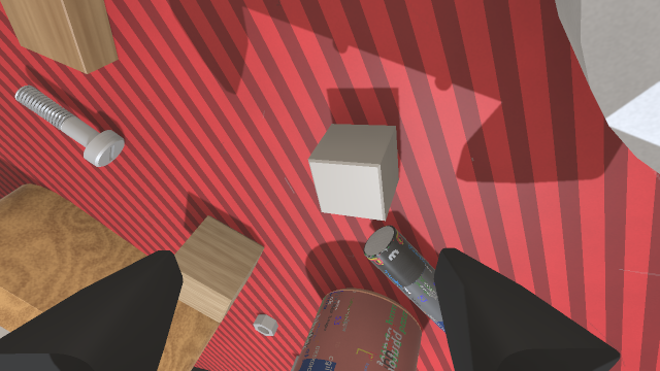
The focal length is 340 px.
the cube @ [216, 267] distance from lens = 22 cm
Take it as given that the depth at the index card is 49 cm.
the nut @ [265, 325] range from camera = 31 cm
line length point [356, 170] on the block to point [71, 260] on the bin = 29 cm
